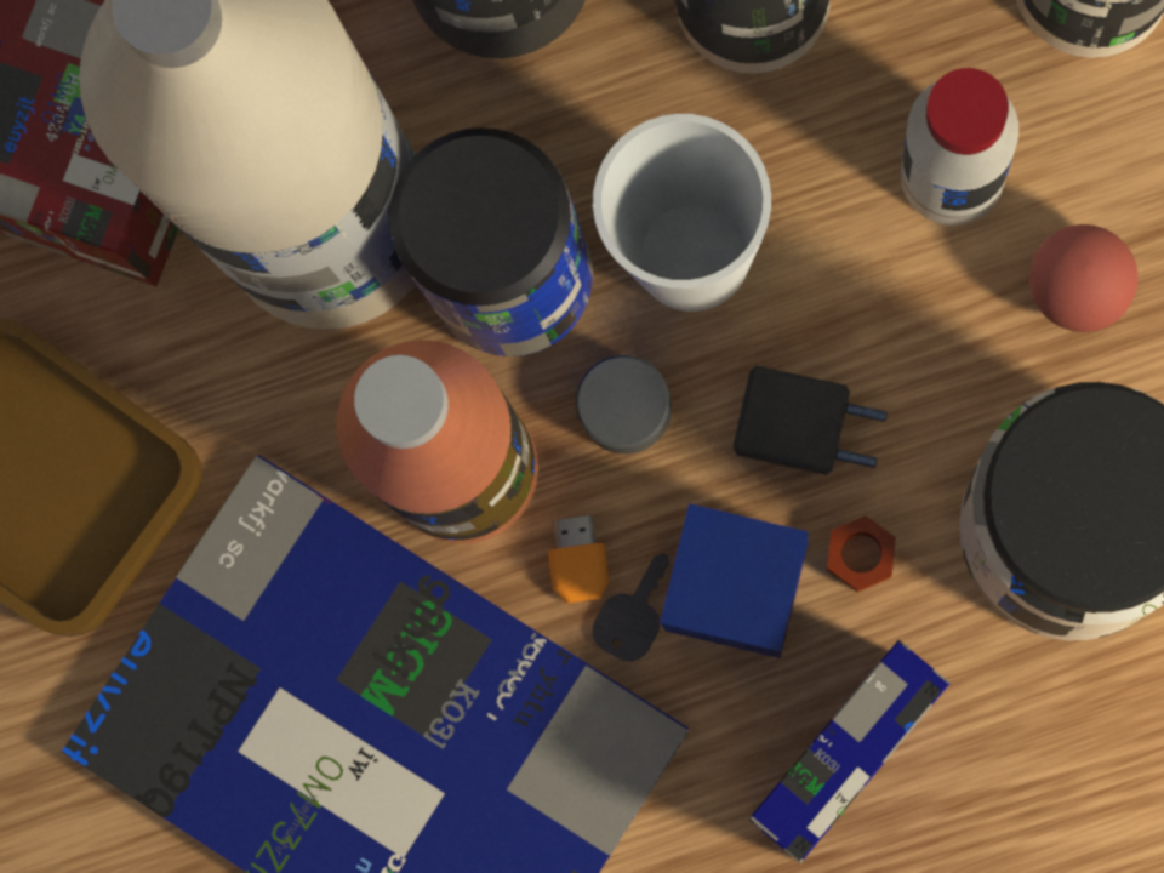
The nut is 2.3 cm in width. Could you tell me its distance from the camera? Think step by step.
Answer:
True size = 2.3 cm (given)
Edge pixels: (830, 550), (892, 557)
Size in pixels = √((892 − 830)² + (557 − 550)²) = 62 px
Focal length ≈ 2920 px
Depth = focal length × true size ÷ size in pixels = 2920 × 2.3 ÷ 62 = 108.3 cm
